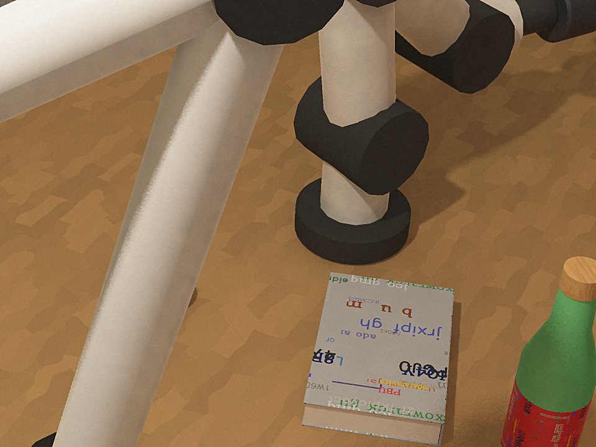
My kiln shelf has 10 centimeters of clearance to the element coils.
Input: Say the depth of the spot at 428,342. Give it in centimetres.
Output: 103 centimeters
